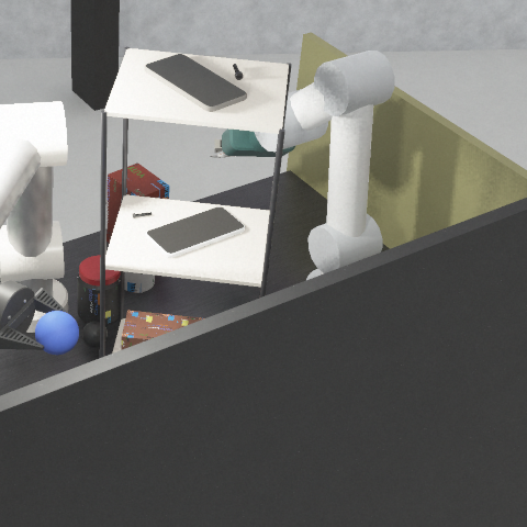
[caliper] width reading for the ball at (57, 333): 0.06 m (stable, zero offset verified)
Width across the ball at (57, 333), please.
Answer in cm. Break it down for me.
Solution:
Real span = 6.0 cm (given)
So the width is 6.0 cm.
